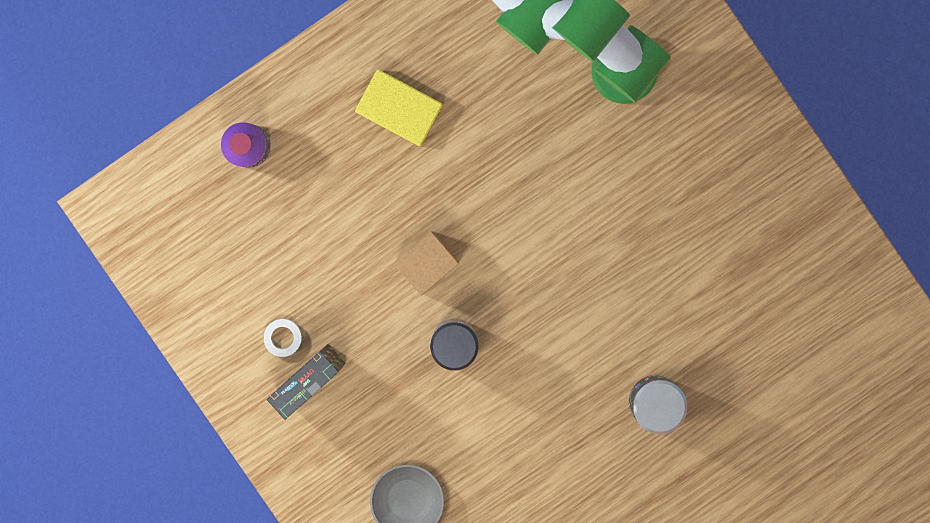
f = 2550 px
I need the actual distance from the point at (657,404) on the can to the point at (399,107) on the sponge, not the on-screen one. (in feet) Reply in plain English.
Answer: The Euclidean distance from the point at (657,404) on the can to the point at (399,107) on the sponge measures 1.8 ft.
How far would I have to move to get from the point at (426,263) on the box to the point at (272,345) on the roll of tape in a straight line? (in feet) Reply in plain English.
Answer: Taking depth into account, the point at (426,263) on the box and the point at (272,345) on the roll of tape are 0.8 ft apart.
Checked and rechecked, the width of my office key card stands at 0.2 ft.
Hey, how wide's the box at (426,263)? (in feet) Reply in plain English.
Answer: For the box at (426,263), the width is 0.2 ft.
